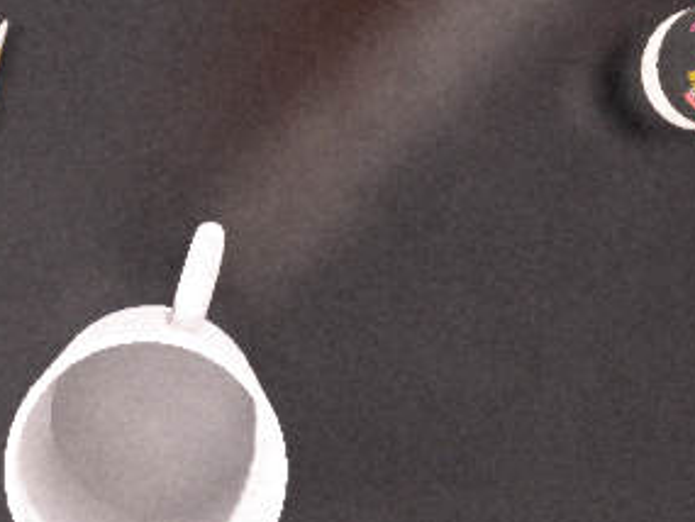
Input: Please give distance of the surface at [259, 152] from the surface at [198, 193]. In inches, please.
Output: Around 1.2 inches
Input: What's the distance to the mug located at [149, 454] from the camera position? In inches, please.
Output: Around 19 inches
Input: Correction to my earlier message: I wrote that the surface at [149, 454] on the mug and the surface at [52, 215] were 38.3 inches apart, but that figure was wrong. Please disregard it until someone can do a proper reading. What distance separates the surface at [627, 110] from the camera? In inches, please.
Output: Around 20 inches
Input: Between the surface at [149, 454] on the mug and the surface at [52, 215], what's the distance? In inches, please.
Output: Around 4.1 inches
